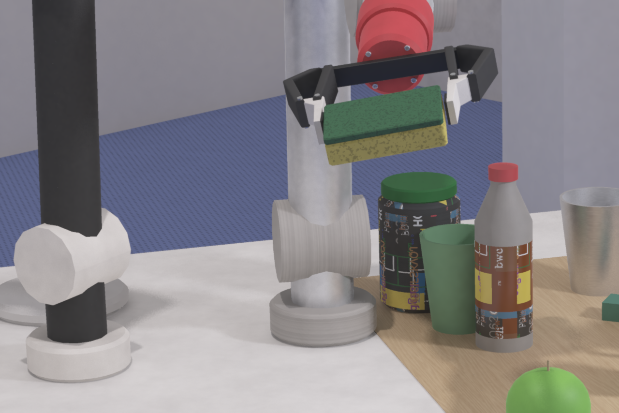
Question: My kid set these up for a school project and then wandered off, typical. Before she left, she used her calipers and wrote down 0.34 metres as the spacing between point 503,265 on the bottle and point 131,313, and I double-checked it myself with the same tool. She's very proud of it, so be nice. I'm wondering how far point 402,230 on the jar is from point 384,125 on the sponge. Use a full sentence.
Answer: The 3D distance between point 384,125 on the sponge and point 402,230 on the jar comes to 0.44 metres.

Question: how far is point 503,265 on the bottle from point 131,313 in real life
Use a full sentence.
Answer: The 3D distance between point 503,265 on the bottle and point 131,313 comes to 0.34 metres.

